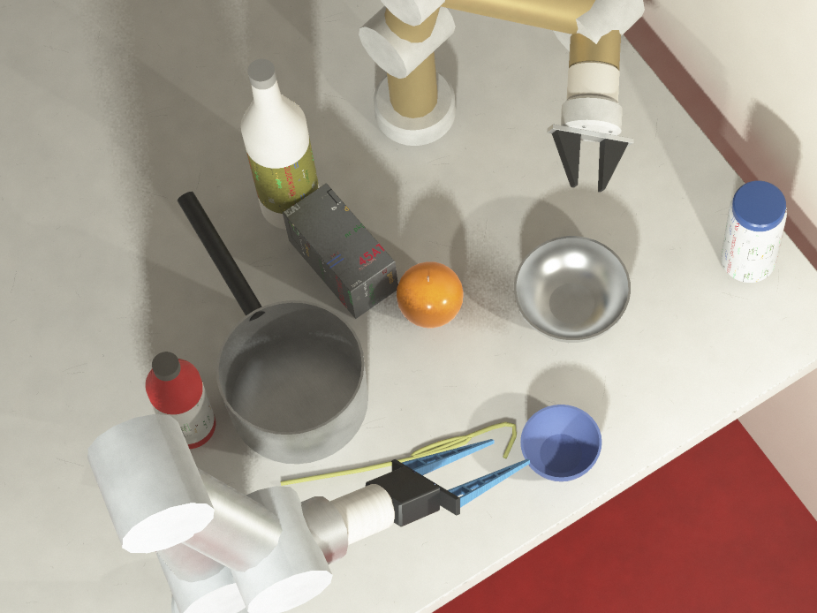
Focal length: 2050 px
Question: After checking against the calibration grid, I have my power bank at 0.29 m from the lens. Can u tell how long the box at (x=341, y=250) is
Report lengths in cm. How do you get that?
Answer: Depth ≈ 246.6 cm
Edge pixels: (299, 201), (382, 299)
Size in pixels = √((382 − 299)² + (299 − 201)²) = 128 px
Real size = depth × size in pixels ÷ focal length = 246.6 × 128 ÷ 2050 = 15.4 cm
